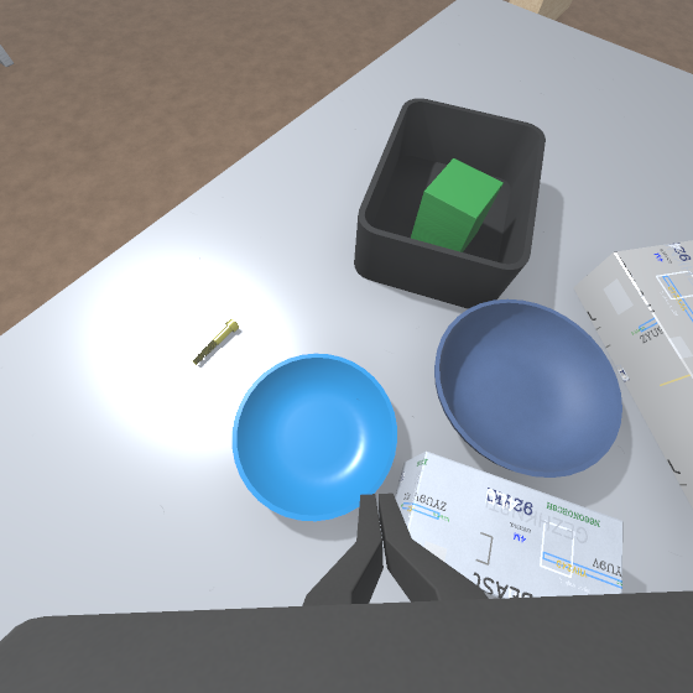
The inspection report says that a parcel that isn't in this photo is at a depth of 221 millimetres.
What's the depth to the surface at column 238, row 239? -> Around 299 millimetres.
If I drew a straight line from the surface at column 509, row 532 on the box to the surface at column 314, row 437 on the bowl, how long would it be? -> Around 122 millimetres.
